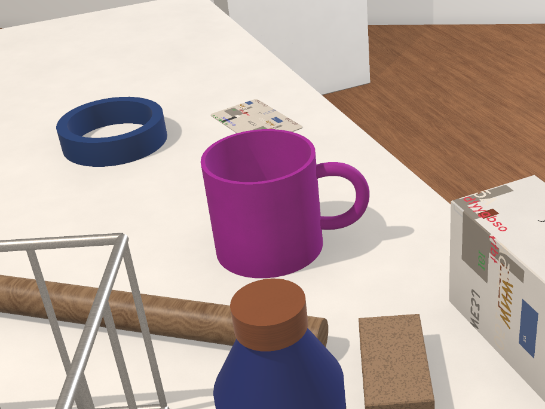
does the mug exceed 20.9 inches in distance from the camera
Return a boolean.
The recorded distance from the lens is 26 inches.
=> true
